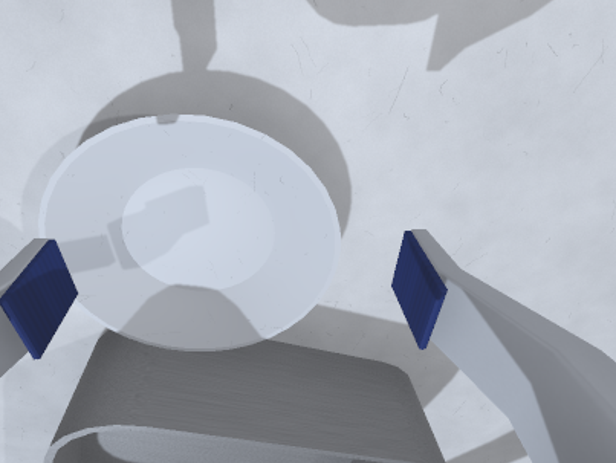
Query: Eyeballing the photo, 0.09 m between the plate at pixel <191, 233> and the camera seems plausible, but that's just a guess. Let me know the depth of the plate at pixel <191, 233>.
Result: 0.19 m
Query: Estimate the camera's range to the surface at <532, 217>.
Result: 0.227 m
